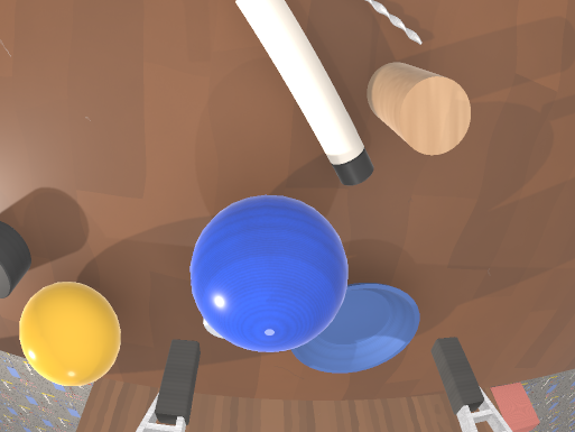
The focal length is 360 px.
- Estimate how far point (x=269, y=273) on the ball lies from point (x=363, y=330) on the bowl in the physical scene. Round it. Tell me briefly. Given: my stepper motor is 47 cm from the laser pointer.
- About 12 cm.
